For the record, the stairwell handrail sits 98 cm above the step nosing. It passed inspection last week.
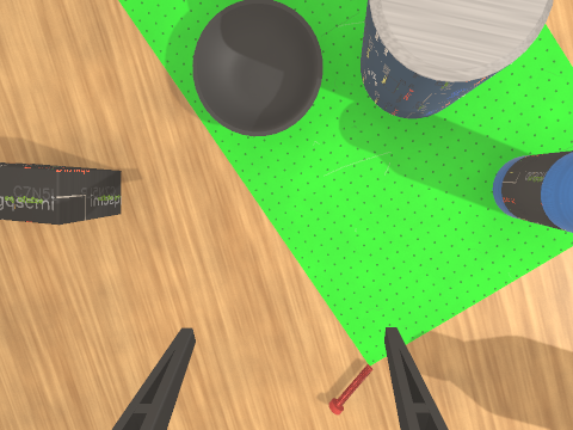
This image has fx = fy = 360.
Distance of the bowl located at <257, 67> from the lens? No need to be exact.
26 cm
